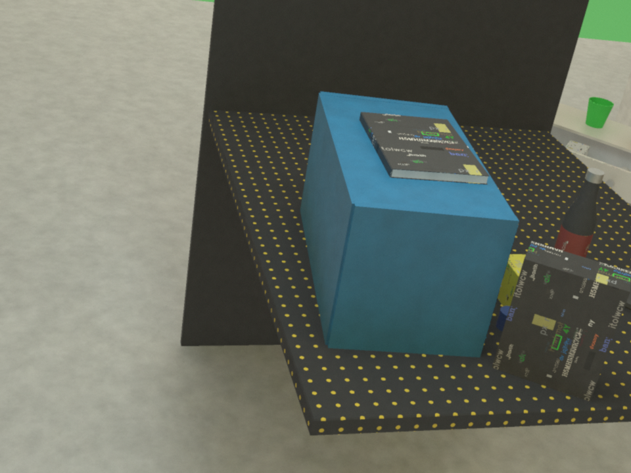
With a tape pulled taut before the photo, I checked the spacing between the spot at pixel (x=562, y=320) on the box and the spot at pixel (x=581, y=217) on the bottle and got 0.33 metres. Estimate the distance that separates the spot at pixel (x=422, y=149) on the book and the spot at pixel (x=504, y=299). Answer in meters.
0.31 metres
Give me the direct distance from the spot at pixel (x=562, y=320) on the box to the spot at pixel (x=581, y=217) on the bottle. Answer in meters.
0.33 metres
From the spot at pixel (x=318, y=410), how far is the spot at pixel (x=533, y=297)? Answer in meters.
0.36 metres
